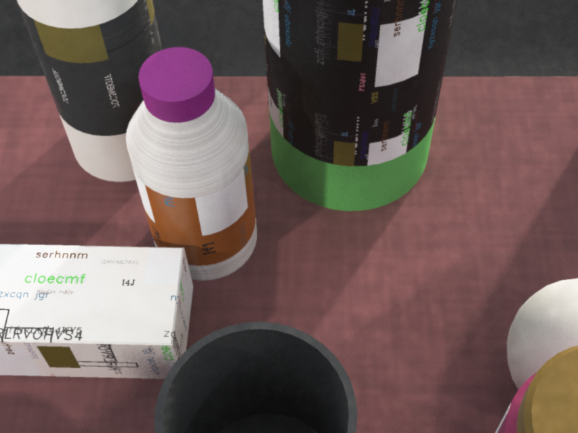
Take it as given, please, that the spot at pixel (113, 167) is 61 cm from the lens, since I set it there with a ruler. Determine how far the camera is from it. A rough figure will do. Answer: 61 cm
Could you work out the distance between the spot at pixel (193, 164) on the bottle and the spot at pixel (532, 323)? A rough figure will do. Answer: 21 cm
